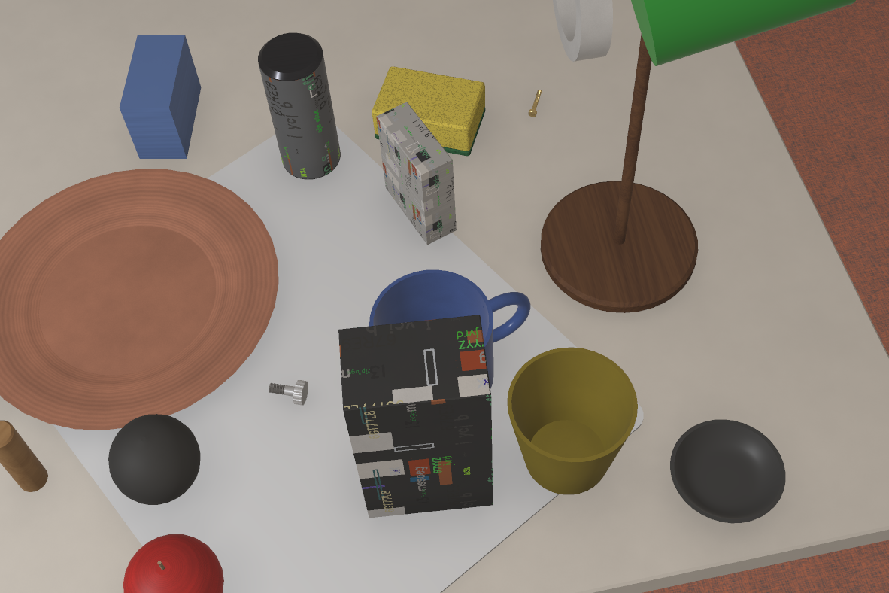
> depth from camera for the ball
The camera is 33 inches from the ball.
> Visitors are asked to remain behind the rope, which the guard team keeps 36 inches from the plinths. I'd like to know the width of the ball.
Just about 2.6 inches.
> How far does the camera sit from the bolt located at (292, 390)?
The camera is 36.2 inches from the bolt located at (292, 390).
